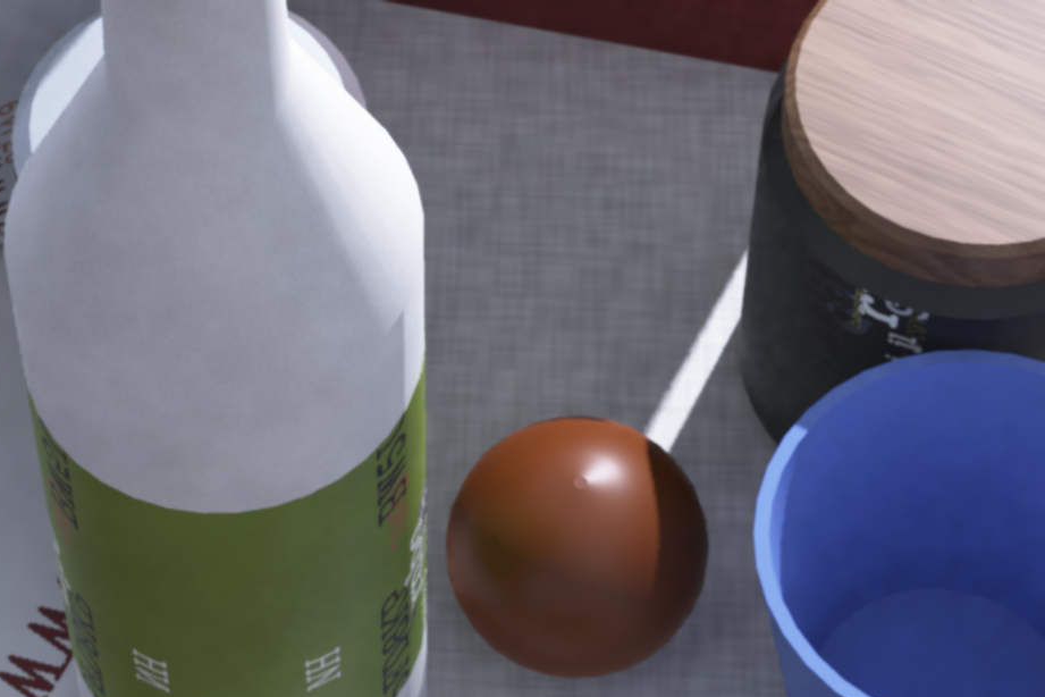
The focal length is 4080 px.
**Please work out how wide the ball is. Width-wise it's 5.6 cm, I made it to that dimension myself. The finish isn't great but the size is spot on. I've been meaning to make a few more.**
5.6 cm

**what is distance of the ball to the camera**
85.7 cm

